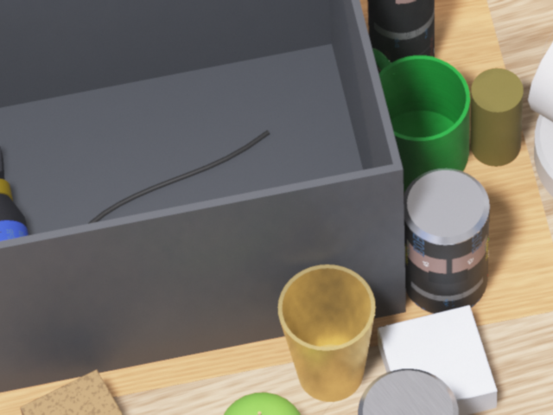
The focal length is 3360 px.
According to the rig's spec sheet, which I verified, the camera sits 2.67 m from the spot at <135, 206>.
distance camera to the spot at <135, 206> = 2.67 m
